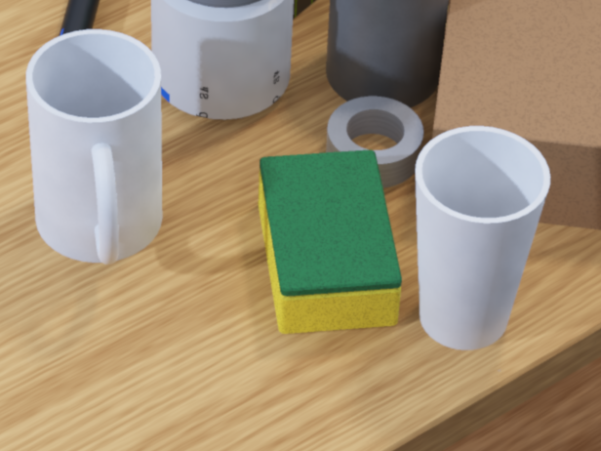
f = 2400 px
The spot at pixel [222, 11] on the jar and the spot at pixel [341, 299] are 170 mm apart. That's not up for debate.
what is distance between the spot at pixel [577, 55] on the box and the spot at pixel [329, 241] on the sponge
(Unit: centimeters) Approx. 17.5 cm
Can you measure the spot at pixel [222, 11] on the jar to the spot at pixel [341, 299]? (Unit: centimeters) 17 cm
